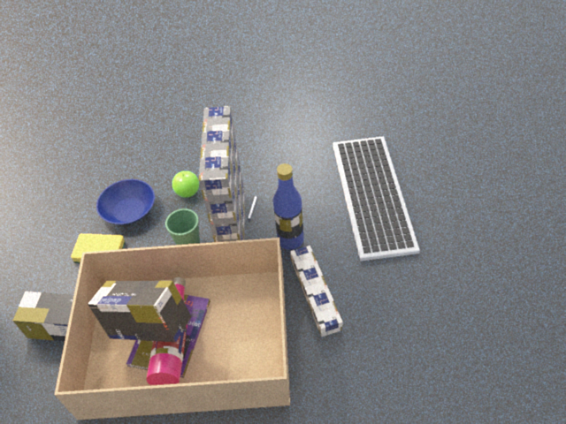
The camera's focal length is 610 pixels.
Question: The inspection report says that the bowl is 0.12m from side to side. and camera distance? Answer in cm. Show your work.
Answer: True size = 12.0 cm (given)
Endpoints: (96, 202), (153, 202)
Size in the image = 153 - 96 = 57 px
Distance = focal length * true size / size in the image = 610 * 12.0 / 57 = 128.4 cm
